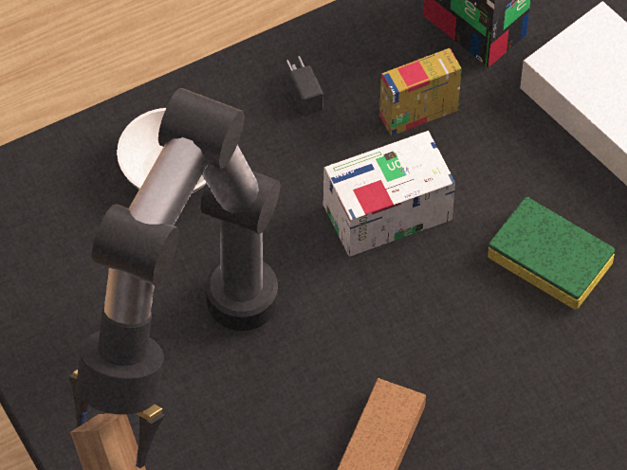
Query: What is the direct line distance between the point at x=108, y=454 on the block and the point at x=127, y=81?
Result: 1.6 meters
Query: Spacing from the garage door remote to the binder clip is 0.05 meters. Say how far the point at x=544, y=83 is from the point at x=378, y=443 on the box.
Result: 0.44 meters
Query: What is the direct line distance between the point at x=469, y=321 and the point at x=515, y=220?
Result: 0.11 meters
